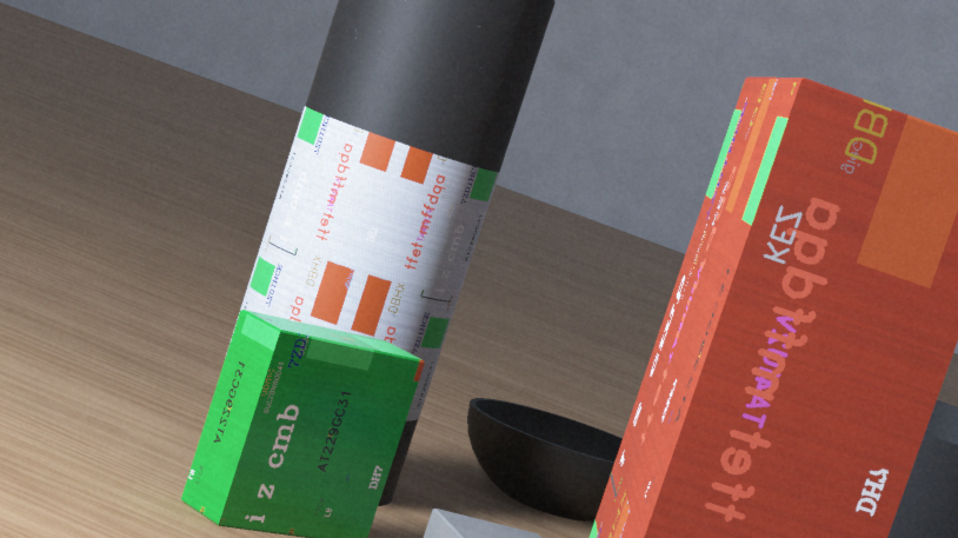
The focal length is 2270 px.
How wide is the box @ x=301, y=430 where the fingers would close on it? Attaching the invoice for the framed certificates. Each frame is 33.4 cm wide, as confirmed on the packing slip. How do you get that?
Distance from the camera: about 88.8 cm
Edge pixels: (210, 404), (391, 461)
Size in the image = sqrt((391 - 210)^2 + (461 - 404)^2) = 190 px
Real size = distance from the camera * size in the image / focal length = 88.8 * 190 / 2270 = 7.4 cm
